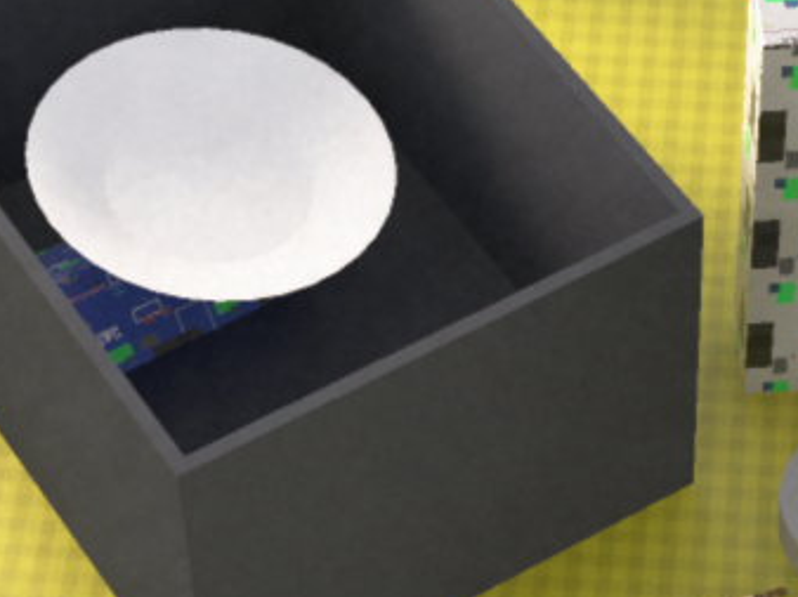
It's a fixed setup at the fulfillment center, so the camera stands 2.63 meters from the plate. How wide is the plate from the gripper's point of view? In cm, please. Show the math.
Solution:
Depth = 263.0 cm (your figure)
Edge pixels: (29, 163), (393, 163)
Size in pixels = 393 - 29 = 364 px
Focal length ≈ 3860 px
Real size = depth · size in pixels / focal length = 263.0 · 364 / 3860 = 24.8 cm
